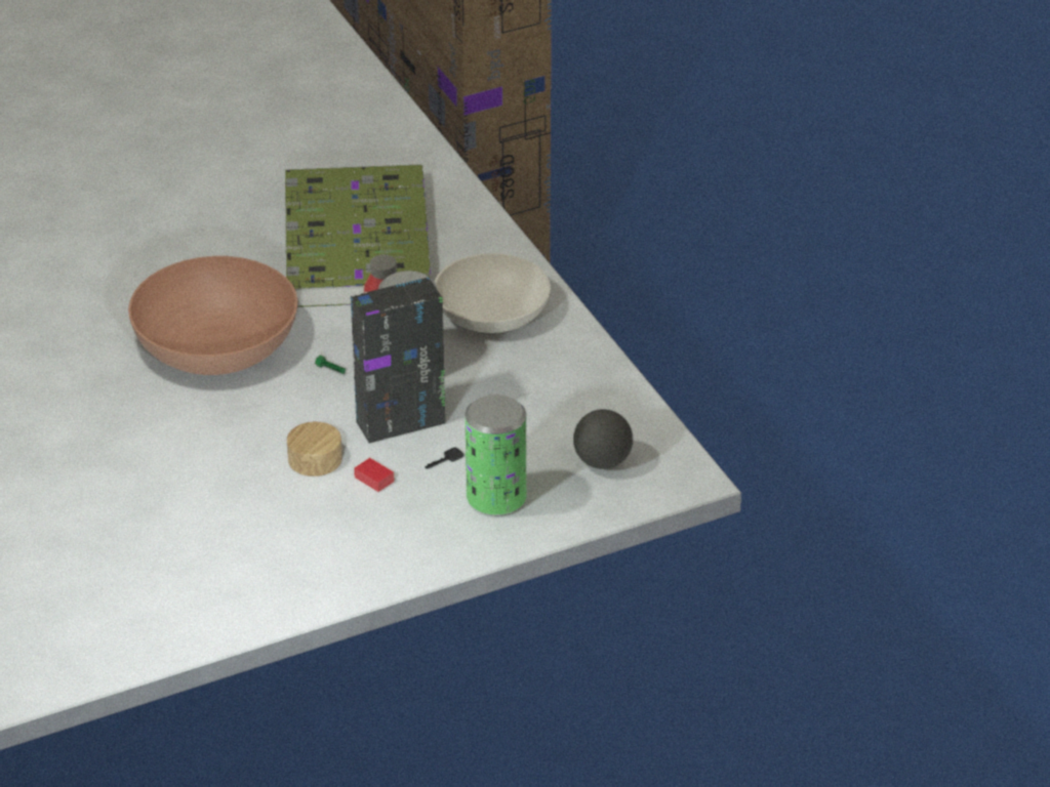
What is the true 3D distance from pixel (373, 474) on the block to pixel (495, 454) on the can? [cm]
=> Looks like 16 centimetres.
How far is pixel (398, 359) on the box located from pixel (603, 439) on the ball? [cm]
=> Estimated: 24 centimetres.
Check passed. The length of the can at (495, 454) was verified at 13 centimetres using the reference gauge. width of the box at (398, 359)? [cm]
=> 10 centimetres
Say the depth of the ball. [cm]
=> 332 centimetres.
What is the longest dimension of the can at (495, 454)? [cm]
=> 13 centimetres end to end.
